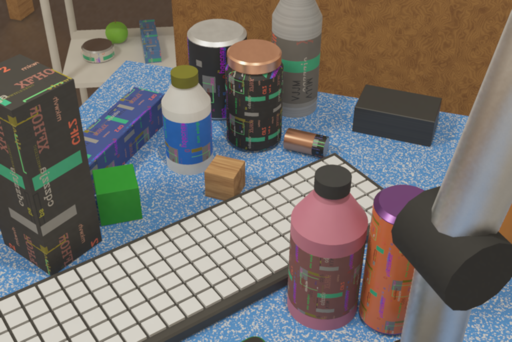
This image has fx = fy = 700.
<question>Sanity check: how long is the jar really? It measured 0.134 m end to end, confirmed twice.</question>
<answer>0.134 m</answer>
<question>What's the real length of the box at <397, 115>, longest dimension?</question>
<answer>About 0.103 m</answer>
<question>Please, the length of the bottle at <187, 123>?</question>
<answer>About 0.13 m</answer>
